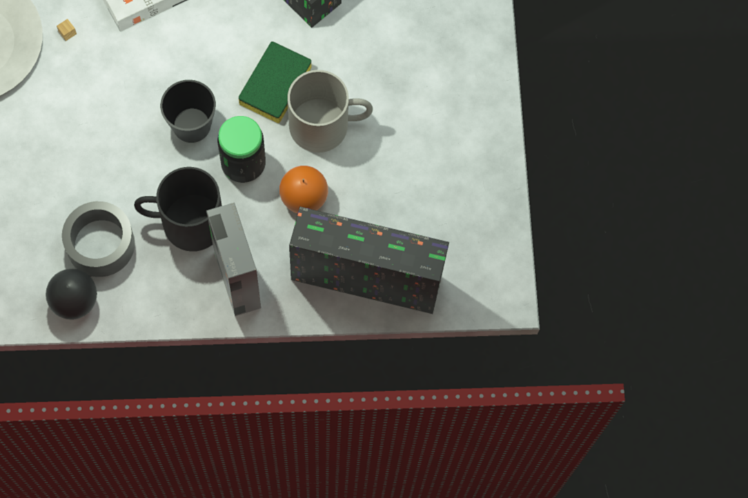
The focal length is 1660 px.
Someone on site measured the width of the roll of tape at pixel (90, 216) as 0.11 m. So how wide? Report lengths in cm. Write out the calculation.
Physical span ≈ 11.0 cm (given)
So the width is 11.0 cm.
